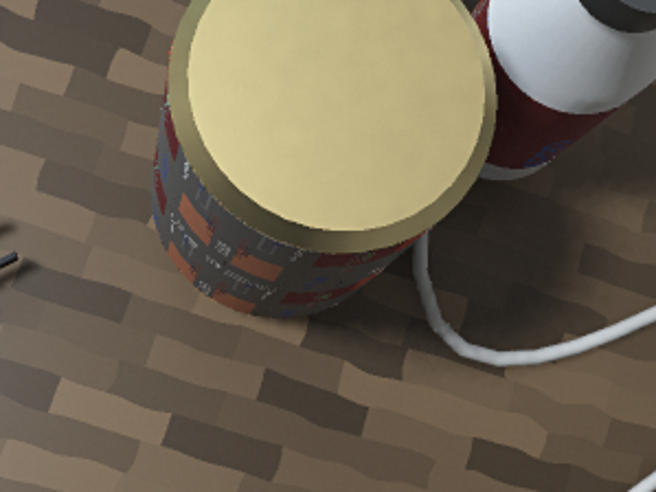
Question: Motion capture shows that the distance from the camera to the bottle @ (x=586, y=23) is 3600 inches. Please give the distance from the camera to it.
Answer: I think there's been a mix-up: it looks like 12.1 inches, not 3600 inches.

